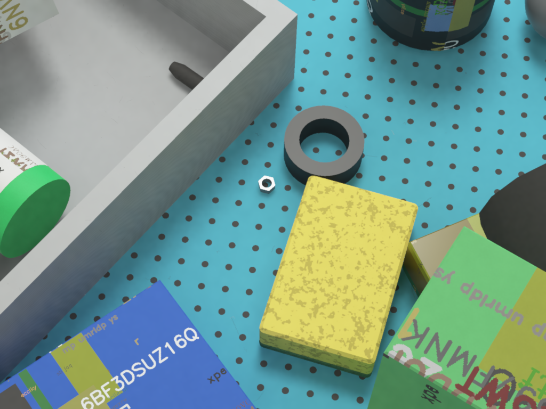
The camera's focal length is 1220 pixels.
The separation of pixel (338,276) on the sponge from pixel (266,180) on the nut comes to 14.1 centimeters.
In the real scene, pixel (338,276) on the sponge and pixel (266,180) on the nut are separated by 14.1 centimeters, point to point.
